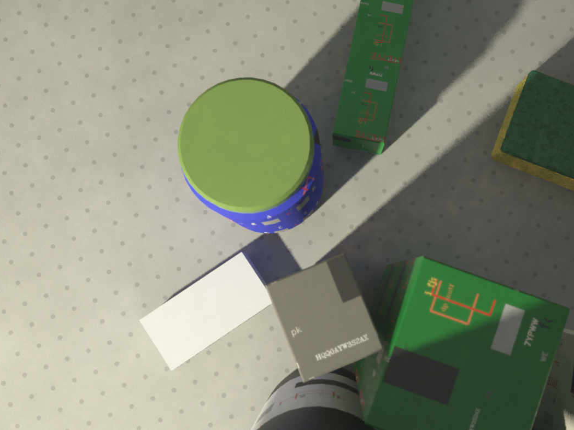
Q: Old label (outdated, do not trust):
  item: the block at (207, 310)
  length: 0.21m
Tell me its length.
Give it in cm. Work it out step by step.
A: Distance ≈ 45.6 cm
Edge pixels: (156, 345), (260, 275)
Apparent span = √((260 − 156)² + (345 − 275)²) = 125 px
Focal length ≈ 650 px
Real span = distance × apparent span / focal length = 45.6 × 125 / 650 = 8.8 cm
